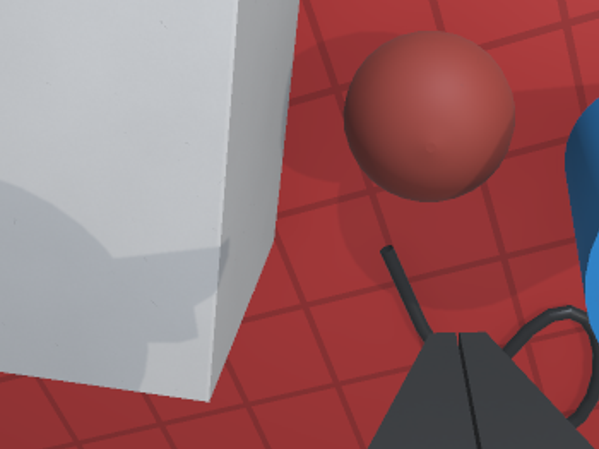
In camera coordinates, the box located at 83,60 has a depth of 154mm.
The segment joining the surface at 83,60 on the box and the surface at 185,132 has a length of 27mm.
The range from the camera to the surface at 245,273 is 219mm.
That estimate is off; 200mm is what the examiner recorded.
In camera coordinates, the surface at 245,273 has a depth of 200mm.
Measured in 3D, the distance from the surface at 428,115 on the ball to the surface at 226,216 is 58mm.
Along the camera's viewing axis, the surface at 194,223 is 154mm out.
